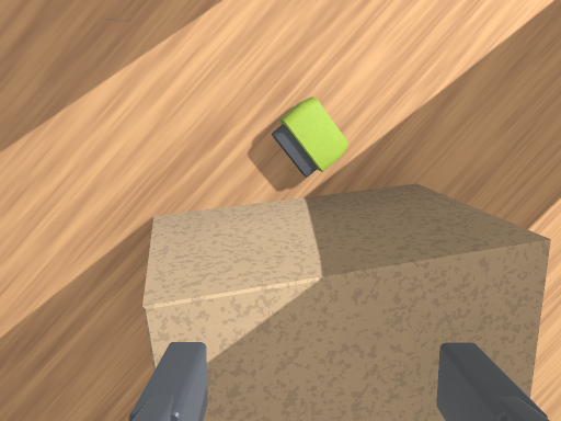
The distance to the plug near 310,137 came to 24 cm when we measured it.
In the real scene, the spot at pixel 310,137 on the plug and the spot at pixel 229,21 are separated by 7.3 cm, point to point.
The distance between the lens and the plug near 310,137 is 24 cm.
